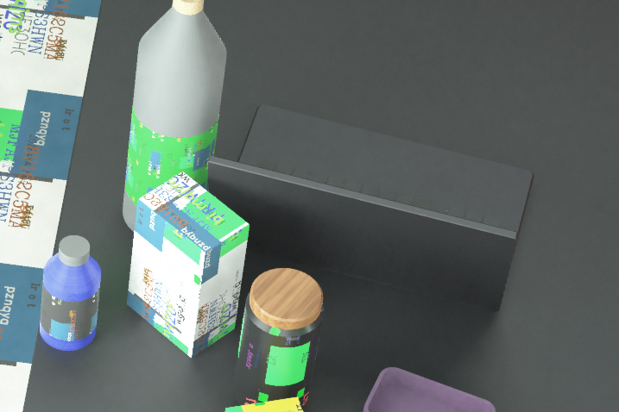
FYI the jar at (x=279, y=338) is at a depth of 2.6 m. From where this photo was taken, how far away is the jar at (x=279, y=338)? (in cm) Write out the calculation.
Distance from the camera = 260.0 cm, as given
Answer: 260.0 cm
